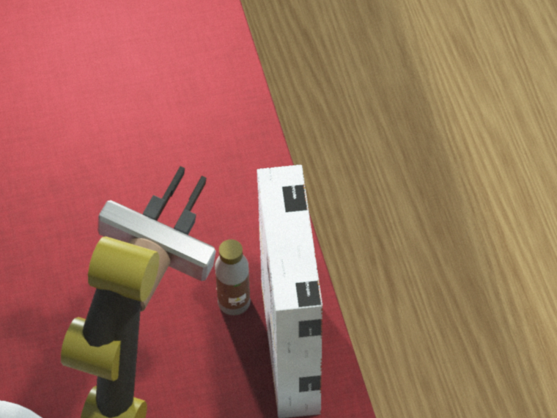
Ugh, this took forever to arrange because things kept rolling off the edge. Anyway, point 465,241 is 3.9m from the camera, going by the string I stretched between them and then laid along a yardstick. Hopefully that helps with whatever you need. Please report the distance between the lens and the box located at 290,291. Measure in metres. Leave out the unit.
2.42
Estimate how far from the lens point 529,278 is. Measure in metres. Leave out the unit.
3.85
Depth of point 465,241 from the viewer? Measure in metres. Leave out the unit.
3.9
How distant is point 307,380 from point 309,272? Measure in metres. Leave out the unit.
0.21
